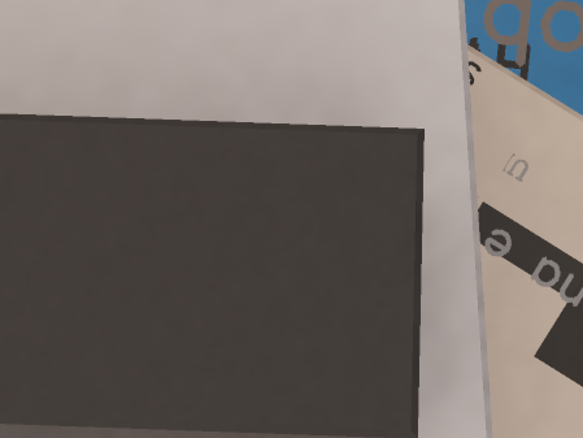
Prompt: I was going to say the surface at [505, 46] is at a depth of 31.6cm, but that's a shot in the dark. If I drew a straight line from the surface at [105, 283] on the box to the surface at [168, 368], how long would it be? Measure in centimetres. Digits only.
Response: 1

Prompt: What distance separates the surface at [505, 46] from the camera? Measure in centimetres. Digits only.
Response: 42.9

